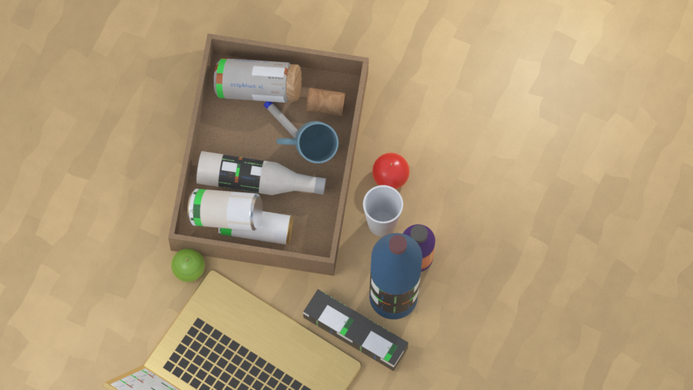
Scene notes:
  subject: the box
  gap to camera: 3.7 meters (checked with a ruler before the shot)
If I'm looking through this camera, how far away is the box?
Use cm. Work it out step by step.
Depth = 370.0 cm (your figure)
So the depth is 370.0 cm.
